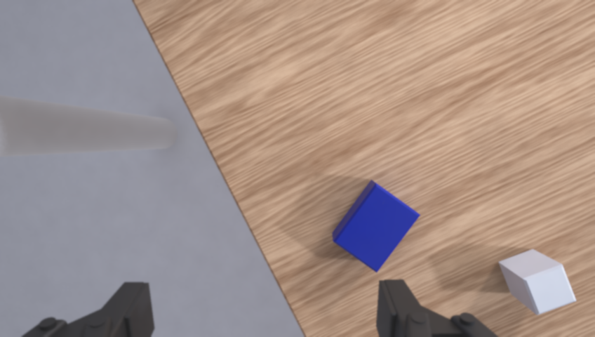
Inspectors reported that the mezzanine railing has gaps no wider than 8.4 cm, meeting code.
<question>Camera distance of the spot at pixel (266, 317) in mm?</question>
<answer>1259 mm</answer>
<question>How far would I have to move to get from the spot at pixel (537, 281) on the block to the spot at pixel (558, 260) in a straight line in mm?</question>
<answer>52 mm</answer>
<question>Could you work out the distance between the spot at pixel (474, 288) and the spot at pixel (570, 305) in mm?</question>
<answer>68 mm</answer>
